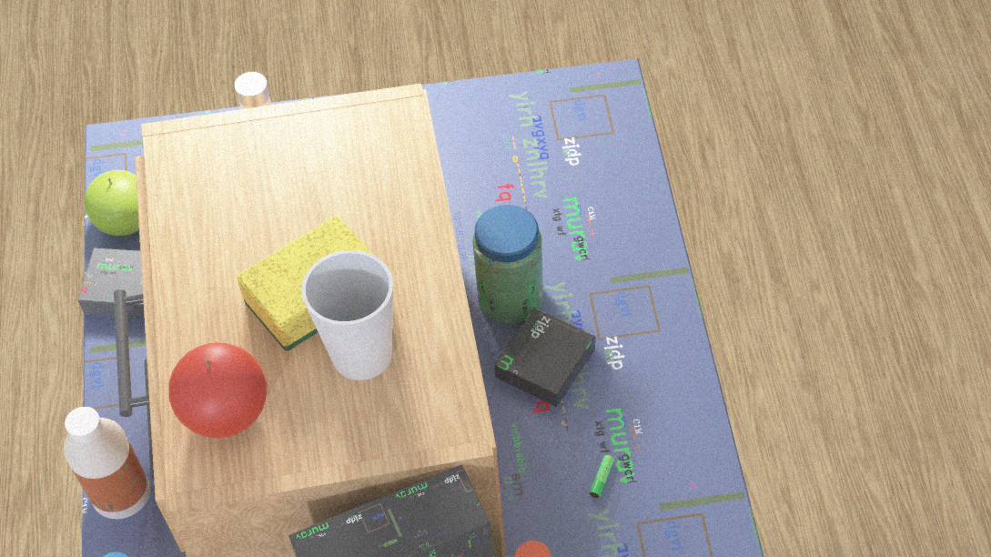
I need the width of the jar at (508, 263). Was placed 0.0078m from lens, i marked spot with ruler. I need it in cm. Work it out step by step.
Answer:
0.0078m can't be right, so I'll go by the picture.
Depth: about 151.2 cm
Opposite edges: (475, 266), (542, 260)
Size in pixels = sqrt((542 - 475)^2 + (266 - 260)^2) = 67 px
Focal length: about 1530 px
True size = depth * size in pixels / focal length = 151.2 * 67 / 1530 = 6.6 cm
